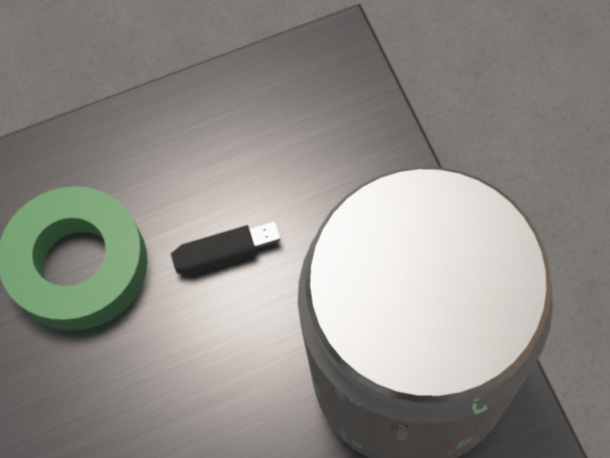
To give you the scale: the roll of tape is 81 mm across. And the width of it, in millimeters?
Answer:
81 mm
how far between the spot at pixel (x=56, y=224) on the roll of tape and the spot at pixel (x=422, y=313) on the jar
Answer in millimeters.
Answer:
283 mm
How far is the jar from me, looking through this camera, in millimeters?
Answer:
478 mm
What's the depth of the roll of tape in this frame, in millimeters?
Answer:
654 mm
